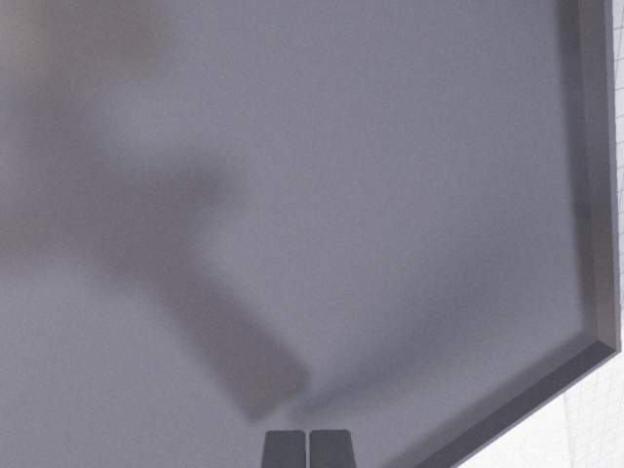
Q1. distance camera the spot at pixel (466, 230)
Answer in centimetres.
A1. 14.9 cm

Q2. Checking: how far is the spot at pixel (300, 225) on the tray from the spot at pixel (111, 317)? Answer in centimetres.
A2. 5.3 cm

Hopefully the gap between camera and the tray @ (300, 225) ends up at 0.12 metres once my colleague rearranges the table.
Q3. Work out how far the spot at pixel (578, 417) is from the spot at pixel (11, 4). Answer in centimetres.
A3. 27 cm

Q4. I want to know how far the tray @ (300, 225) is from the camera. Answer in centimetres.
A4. 12.5 cm

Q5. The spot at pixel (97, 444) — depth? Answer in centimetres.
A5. 12.5 cm

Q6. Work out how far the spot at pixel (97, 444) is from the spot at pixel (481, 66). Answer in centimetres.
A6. 14.8 cm

